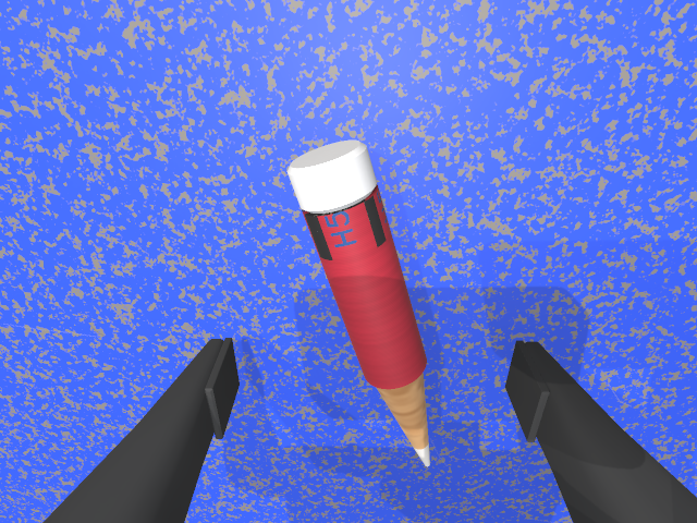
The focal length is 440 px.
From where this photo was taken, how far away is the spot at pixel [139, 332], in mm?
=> Approximately 117mm.
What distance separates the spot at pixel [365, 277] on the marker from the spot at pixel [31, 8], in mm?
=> Close to 80mm.
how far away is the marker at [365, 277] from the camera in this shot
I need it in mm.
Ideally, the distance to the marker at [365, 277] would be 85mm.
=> Depth: 87mm.
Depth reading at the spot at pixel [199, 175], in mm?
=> Depth: 95mm.
